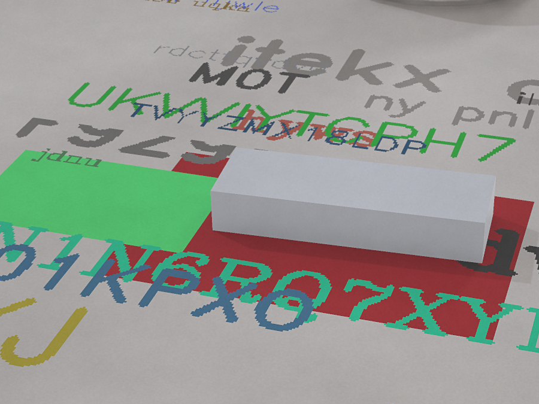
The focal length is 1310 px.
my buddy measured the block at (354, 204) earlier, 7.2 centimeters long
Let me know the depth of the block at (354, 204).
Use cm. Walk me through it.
Actual size = 7.2 cm (your figure)
Opposite edges: (211, 188), (491, 219)
Size in pixels = sqrt((491 - 211)**2 + (219 - 188)**2) = 282 px
Distance from the camera = focal length * actual size / size in pixels = 1310 * 7.2 / 282 = 33.4 cm
